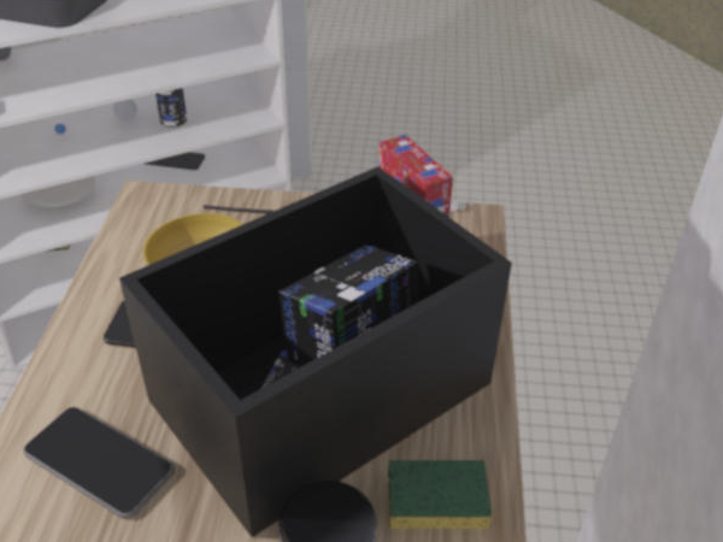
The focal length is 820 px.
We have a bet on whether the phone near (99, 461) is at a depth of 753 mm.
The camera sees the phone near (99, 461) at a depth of 789 mm.
